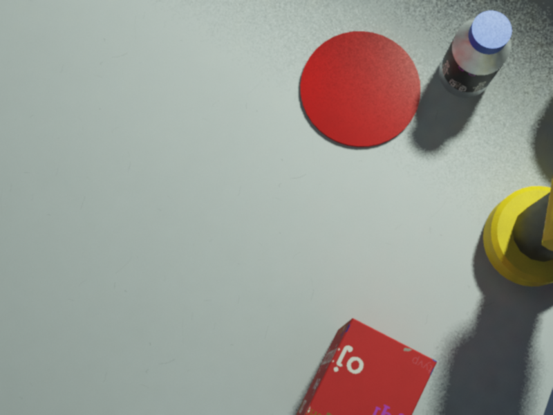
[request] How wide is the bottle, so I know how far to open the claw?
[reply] 43 millimetres
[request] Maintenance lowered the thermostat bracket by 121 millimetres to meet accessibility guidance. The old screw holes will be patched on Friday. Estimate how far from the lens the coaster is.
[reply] 768 millimetres
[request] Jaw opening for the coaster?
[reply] 102 millimetres
